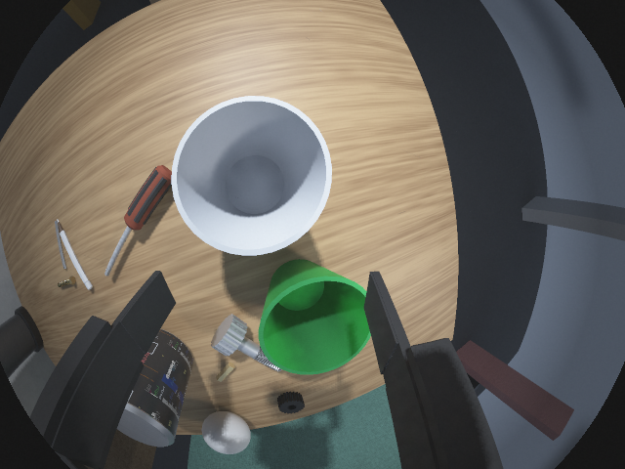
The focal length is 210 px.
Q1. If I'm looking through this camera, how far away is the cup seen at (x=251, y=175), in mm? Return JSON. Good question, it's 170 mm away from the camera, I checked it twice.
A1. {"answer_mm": 170}

